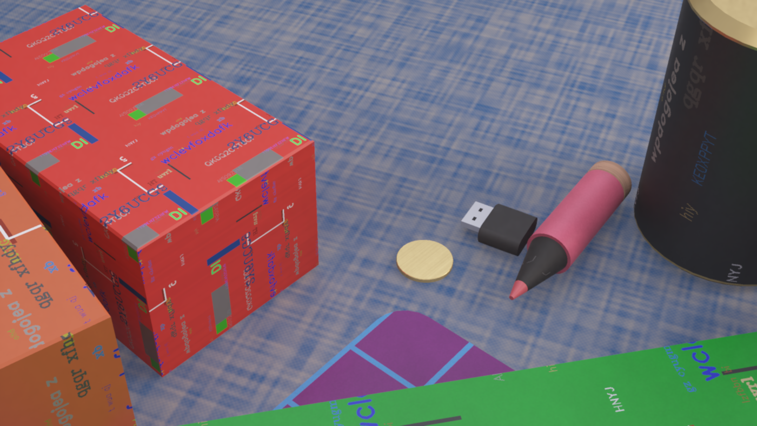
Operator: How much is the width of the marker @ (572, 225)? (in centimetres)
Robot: 1.8
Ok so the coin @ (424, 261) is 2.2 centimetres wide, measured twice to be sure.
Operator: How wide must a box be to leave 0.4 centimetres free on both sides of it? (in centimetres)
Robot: 3
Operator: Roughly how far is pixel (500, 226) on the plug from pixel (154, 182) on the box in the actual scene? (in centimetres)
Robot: 14
